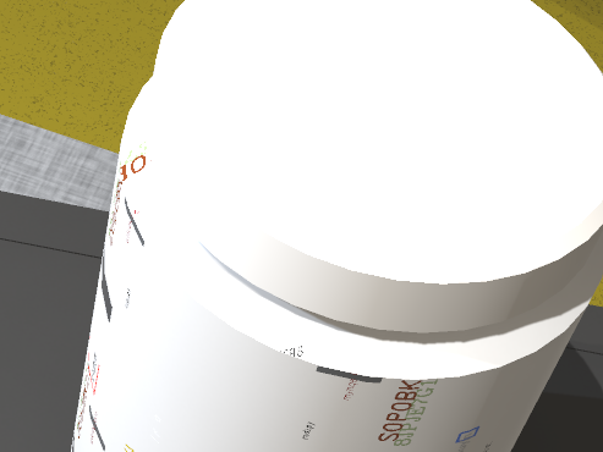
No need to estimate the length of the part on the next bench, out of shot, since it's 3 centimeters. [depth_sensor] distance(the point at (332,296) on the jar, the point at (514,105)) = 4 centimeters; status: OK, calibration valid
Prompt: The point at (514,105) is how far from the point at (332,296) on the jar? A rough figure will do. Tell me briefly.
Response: I get 4 centimeters.

